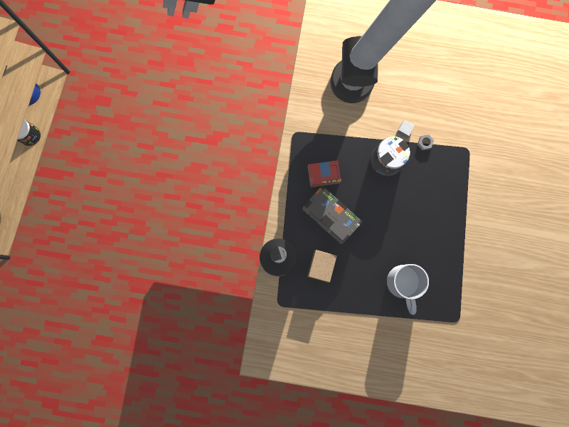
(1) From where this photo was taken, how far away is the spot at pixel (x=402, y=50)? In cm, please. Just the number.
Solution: 155.3
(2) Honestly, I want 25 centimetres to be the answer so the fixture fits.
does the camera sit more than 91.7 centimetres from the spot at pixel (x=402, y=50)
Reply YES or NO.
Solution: YES
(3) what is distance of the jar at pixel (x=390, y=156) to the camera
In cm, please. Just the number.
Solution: 142.5
